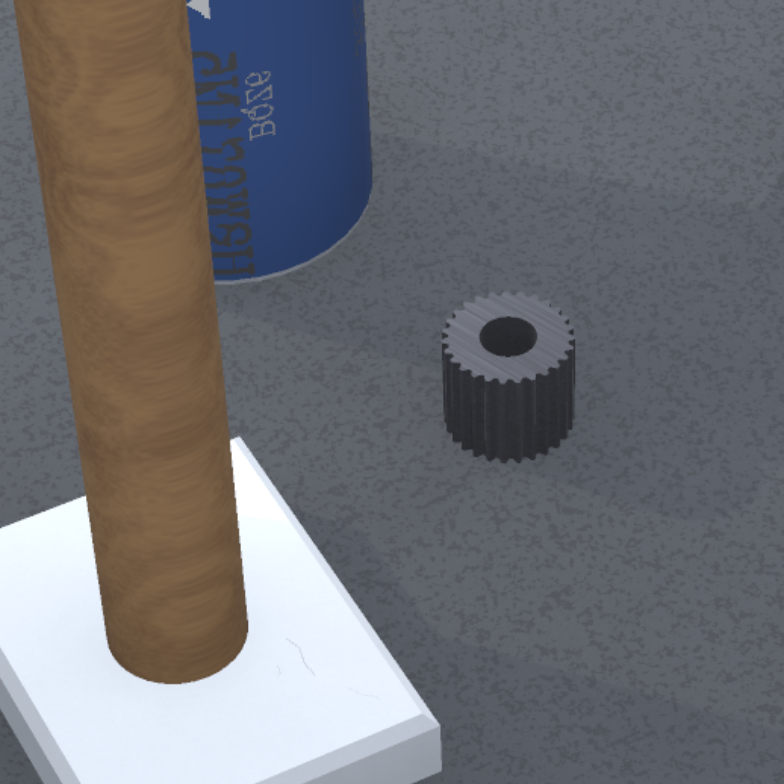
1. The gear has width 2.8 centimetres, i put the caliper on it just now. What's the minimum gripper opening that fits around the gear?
2.8 centimetres
